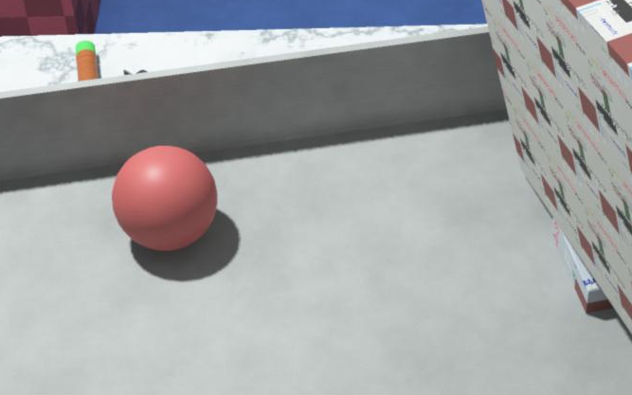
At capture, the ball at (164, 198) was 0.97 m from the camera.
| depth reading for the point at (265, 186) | 1.059 m |
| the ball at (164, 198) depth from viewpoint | 0.97 m |
